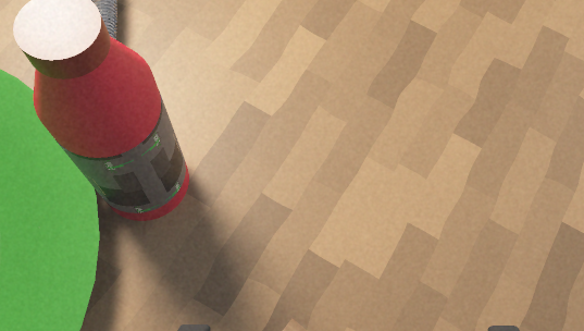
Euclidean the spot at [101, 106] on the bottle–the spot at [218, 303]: 142 mm
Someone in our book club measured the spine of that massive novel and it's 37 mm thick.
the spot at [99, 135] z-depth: 256 mm
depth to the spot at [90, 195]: 339 mm
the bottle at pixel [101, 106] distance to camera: 246 mm
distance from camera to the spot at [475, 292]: 345 mm
